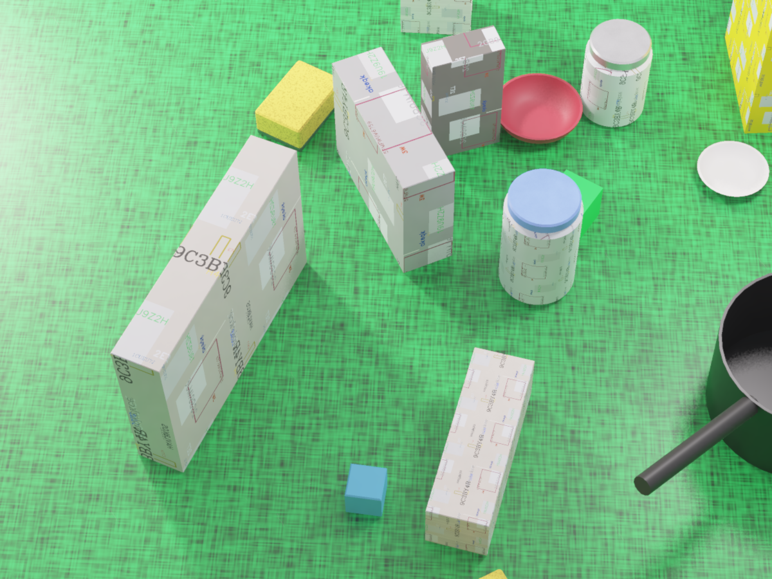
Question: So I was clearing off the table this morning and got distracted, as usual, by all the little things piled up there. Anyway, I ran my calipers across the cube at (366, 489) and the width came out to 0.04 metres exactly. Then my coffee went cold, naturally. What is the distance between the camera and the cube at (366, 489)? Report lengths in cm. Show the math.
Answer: Real span = 4.0 cm (given)
Edge pixels: (346, 487), (385, 492)
Span in pixels = sqrt((385 - 346)**2 + (492 - 487)**2) = 39 px
Focal length ~ 1640 px
Distance = focal length * real span / span in pixels = 1640 * 4.0 / 39 = 168.2 cm
